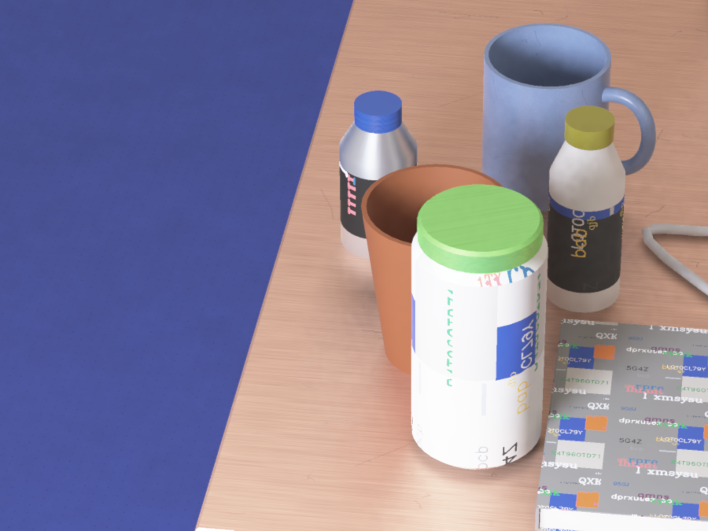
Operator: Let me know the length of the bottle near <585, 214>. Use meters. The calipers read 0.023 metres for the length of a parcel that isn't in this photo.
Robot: 0.13
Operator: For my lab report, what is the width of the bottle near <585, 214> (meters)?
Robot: 0.05
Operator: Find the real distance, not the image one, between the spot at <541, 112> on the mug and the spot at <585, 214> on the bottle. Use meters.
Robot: 0.11
